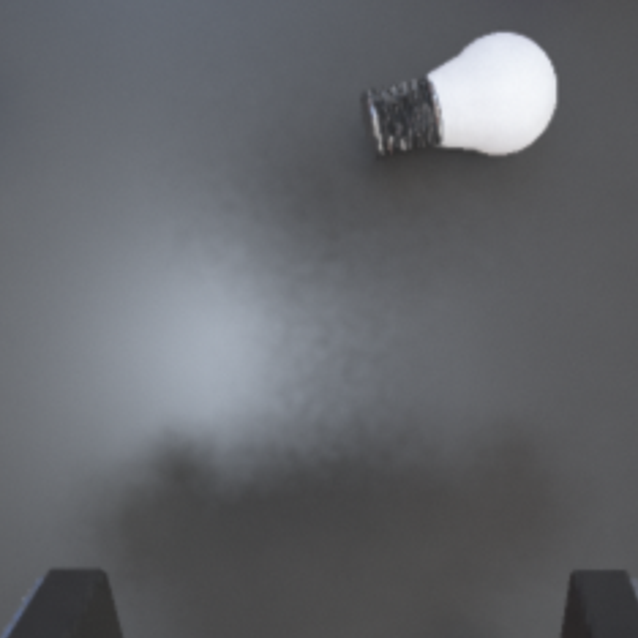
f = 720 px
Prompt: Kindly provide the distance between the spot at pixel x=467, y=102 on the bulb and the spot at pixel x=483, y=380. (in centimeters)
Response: around 7.6cm

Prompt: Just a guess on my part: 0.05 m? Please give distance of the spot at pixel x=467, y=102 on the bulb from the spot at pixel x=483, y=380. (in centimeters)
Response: around 7.6cm

